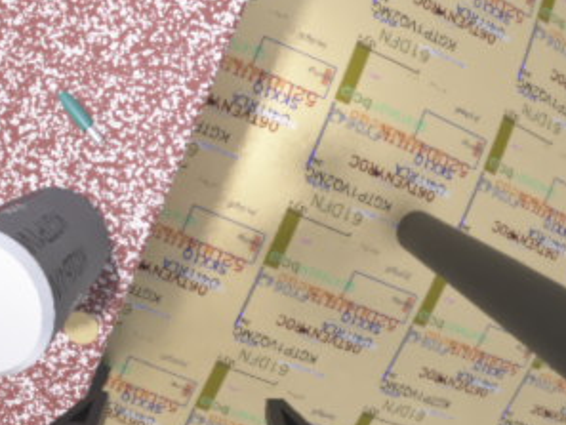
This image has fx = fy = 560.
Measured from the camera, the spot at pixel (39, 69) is 296 millimeters away.
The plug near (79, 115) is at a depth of 295 millimeters.
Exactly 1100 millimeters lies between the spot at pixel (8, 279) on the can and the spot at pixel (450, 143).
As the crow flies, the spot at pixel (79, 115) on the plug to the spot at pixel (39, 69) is 41 millimeters.
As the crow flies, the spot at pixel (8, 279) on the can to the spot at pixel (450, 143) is 1100 millimeters.
